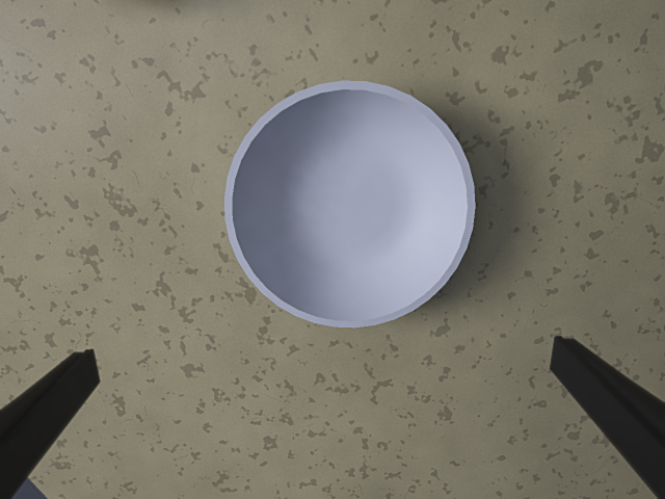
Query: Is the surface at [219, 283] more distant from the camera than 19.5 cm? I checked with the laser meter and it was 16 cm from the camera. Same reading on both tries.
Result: nope
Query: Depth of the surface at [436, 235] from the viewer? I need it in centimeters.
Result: about 14.4 cm
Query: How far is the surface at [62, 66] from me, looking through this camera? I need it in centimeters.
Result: about 14.1 cm
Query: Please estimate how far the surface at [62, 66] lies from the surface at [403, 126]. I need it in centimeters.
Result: about 10.6 cm
